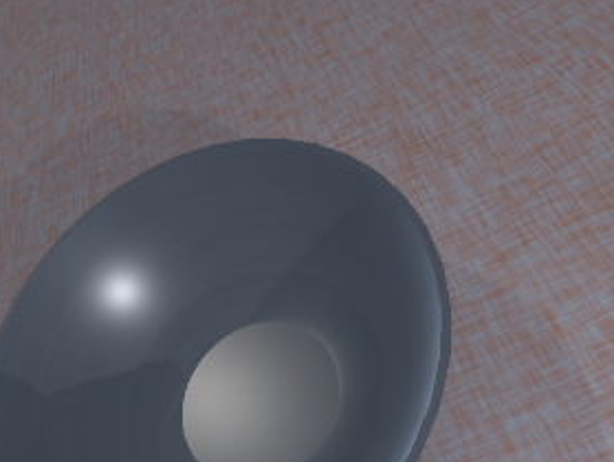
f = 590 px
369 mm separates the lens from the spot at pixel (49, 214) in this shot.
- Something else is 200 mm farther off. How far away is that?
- It works out to 569 mm.
